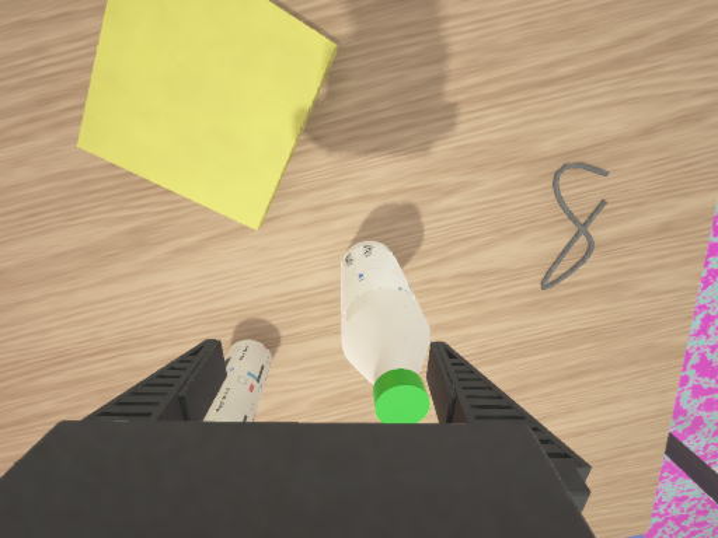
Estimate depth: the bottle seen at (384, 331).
0.197 m
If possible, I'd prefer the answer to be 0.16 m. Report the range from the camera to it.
0.197 m
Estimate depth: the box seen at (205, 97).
0.264 m
